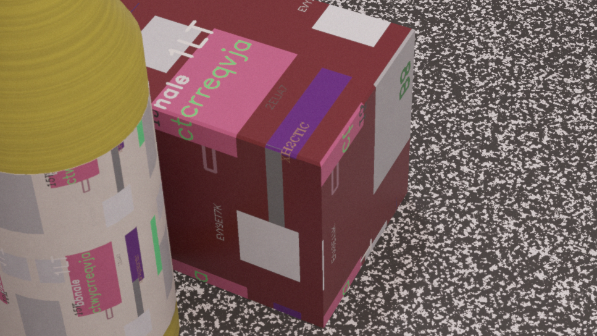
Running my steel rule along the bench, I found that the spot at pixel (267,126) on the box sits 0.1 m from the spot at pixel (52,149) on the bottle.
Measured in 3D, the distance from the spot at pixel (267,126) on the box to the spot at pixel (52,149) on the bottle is 0.1 m.
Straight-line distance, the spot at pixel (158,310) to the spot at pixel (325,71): 0.12 m.
